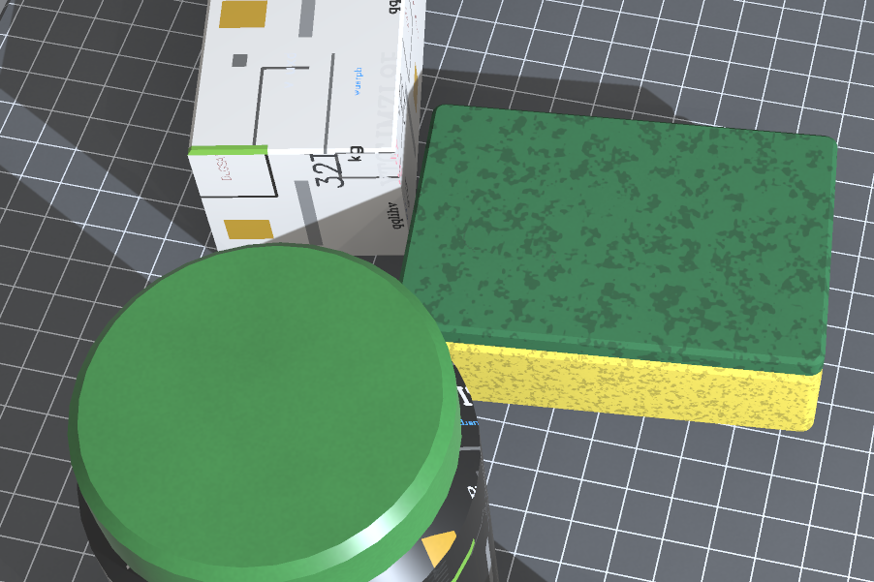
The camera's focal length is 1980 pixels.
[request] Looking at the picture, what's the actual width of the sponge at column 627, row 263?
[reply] 3.4 in
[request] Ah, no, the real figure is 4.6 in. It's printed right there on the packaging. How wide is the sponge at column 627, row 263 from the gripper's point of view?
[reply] 4.6 in
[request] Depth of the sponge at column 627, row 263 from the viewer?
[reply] 21.4 in
